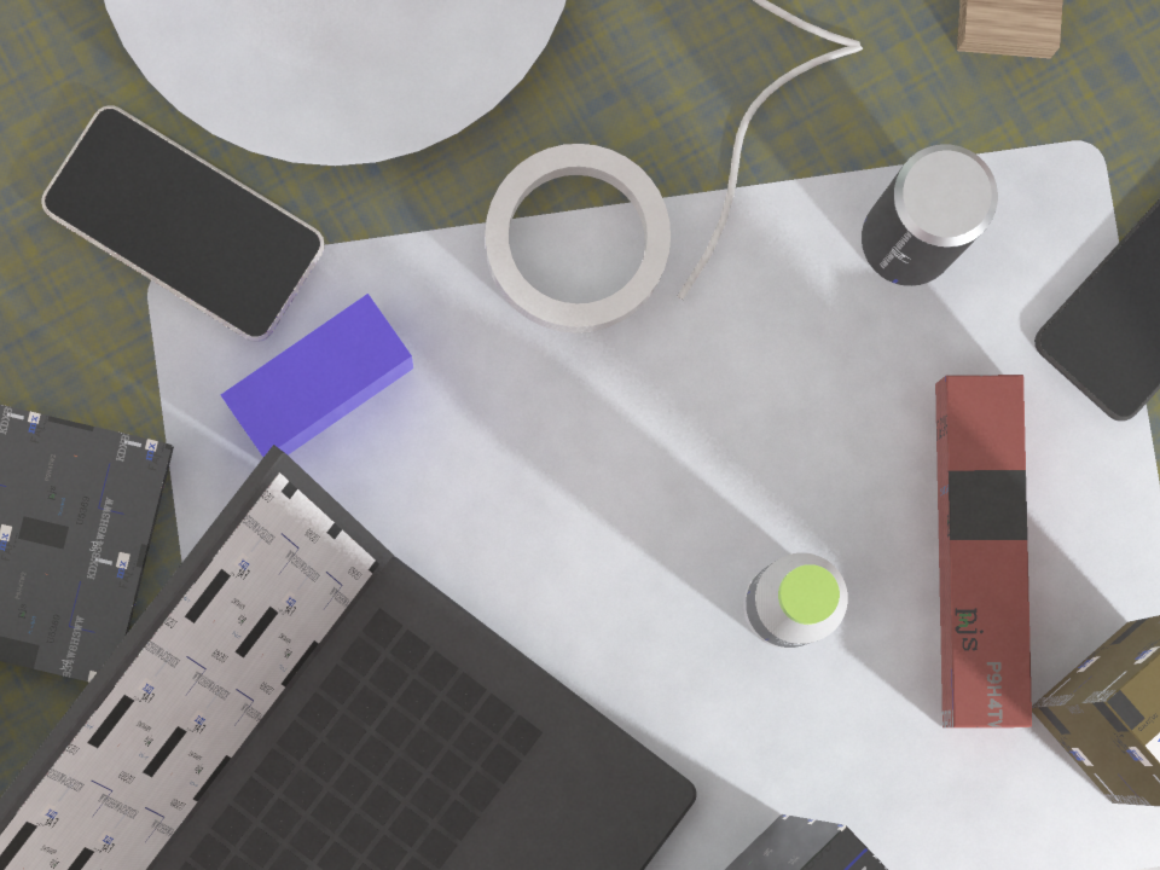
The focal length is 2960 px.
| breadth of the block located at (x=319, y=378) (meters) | 0.05 |
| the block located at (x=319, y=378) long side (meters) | 0.1 |
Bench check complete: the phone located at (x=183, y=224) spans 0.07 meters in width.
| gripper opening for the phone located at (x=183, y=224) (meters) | 0.07 |
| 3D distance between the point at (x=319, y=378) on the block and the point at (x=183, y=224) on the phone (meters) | 0.12 |
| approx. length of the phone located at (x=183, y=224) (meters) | 0.14 |
